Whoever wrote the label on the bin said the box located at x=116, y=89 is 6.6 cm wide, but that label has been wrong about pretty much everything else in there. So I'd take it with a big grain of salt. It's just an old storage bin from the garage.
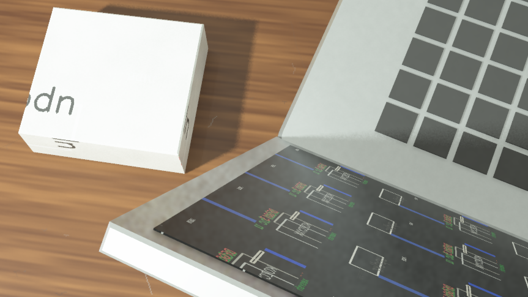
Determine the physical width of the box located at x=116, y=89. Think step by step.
Depth ≈ 41.7 cm
Opposite edges: (34, 76), (198, 99)
Size in the image = √((198 − 34)² + (99 − 76)²) = 166 px
Focal length ≈ 850 px
True size = depth × size in the image ÷ focal length = 41.7 × 166 ÷ 850 = 8.1 cm
